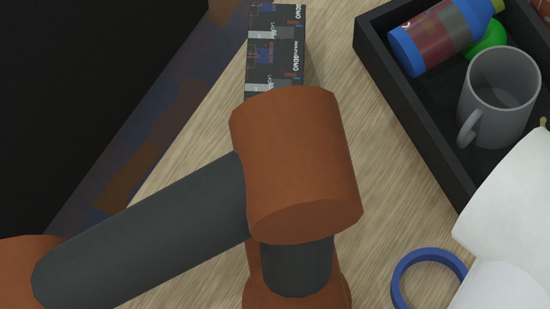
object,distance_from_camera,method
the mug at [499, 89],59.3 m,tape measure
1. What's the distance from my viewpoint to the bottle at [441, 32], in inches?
56in
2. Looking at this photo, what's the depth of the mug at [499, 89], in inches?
59.3 m can't be right. It looks like about 59.3in.
